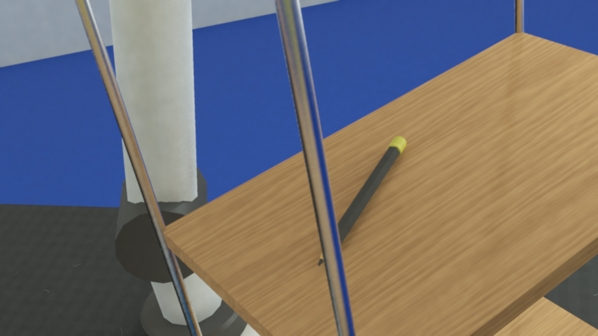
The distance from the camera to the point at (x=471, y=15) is 3.23 m.
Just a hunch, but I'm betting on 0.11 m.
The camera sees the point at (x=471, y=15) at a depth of 3.23 m.
